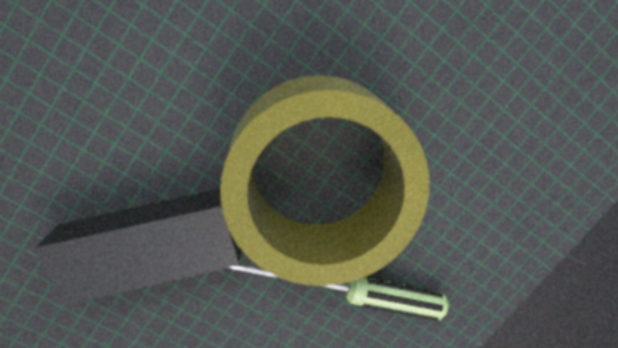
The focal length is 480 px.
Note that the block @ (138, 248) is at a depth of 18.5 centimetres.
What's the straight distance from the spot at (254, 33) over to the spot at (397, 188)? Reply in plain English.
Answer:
7.9 centimetres
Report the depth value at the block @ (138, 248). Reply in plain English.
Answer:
That's given as 18.5 centimetres.
